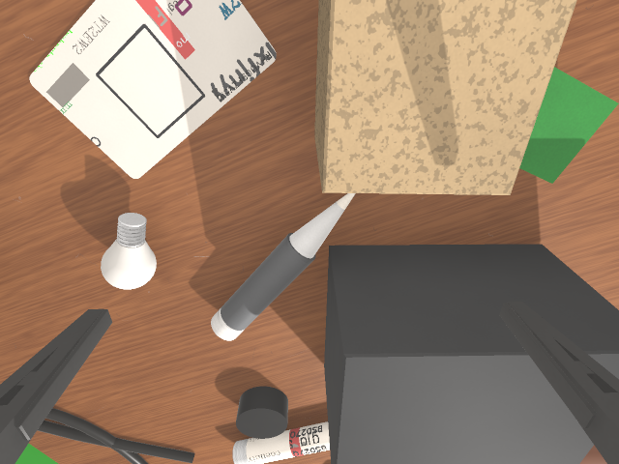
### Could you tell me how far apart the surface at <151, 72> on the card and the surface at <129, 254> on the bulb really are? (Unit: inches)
3.1 inches

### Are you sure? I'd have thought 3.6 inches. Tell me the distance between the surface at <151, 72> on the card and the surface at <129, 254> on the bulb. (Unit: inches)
3.1 inches

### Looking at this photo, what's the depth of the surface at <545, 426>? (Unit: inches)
5.5 inches

